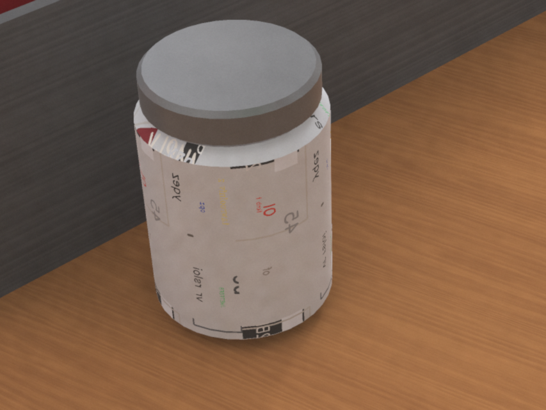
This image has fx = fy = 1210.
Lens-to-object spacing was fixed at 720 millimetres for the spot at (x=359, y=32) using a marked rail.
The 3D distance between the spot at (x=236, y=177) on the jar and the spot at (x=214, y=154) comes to 14 millimetres.
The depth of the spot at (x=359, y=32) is 720 millimetres.
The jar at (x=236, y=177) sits 525 millimetres from the camera.
